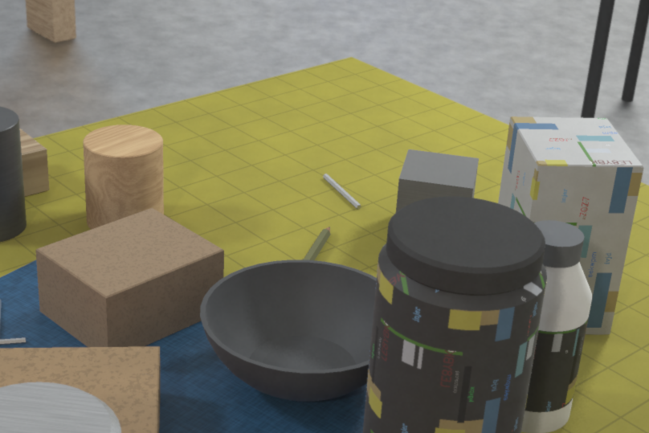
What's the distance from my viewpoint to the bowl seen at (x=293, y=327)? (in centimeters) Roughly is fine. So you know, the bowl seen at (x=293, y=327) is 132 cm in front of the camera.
132
